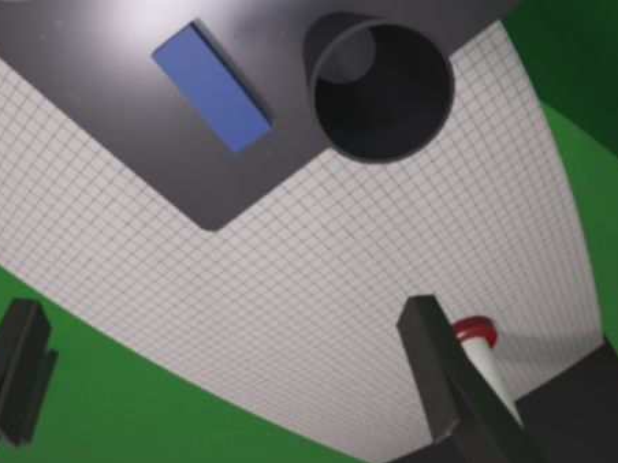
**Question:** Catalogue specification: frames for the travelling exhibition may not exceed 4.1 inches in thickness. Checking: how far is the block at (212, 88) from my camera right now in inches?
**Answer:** 11.2 inches

